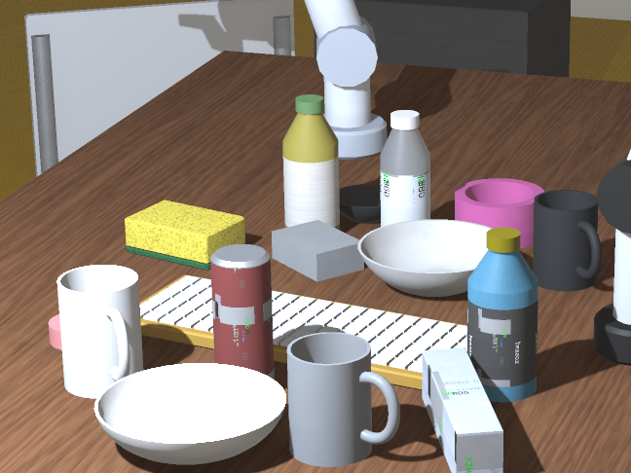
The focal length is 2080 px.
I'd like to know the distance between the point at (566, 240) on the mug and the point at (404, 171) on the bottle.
0.2 meters
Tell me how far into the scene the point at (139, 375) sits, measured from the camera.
1.84 meters
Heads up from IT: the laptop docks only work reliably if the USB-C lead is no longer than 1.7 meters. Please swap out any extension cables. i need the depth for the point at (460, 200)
2.23 meters
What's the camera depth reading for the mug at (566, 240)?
2.09 meters
